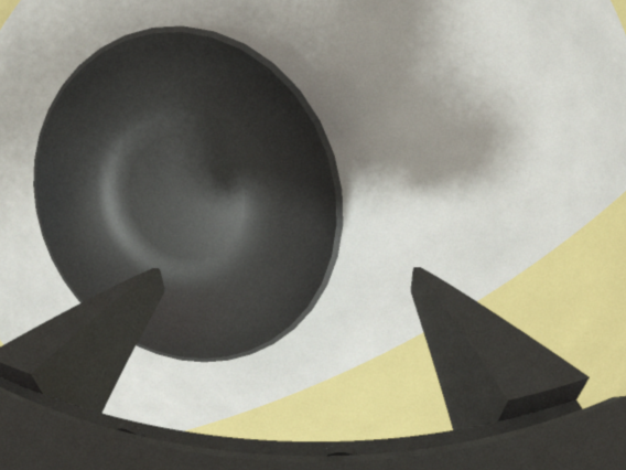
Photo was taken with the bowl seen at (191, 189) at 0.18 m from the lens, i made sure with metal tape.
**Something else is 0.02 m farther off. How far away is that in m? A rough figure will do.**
0.2 m.

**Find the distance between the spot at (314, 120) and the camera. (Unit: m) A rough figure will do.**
0.13 m.

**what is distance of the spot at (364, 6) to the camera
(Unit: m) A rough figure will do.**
0.15 m.

